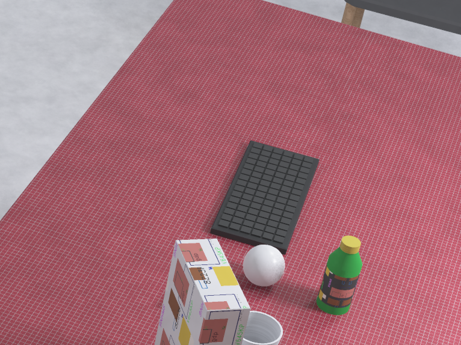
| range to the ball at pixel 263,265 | 229 centimetres |
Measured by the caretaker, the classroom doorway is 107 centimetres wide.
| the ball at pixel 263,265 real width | 6 centimetres |
